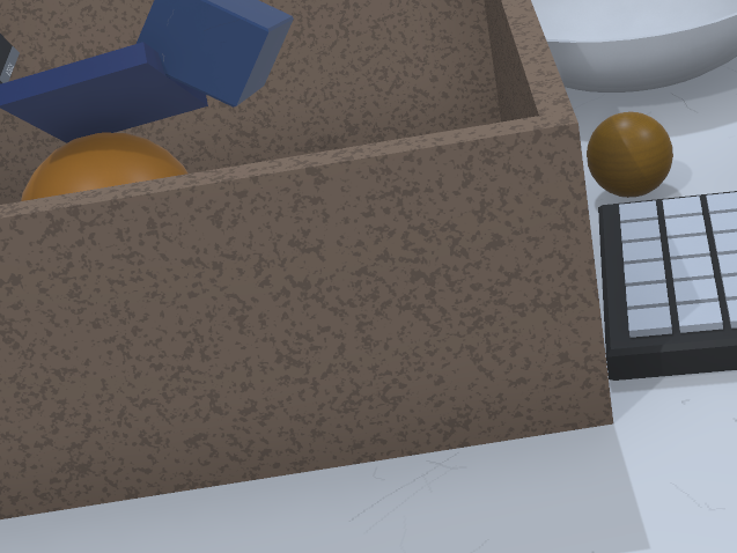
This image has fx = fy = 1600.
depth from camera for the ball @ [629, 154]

724mm

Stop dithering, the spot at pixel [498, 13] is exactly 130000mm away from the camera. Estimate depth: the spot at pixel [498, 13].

I think there's been a mix-up: it looks like 698mm, not 130000mm.

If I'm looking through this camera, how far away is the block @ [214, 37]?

654mm

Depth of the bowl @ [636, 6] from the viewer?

943mm

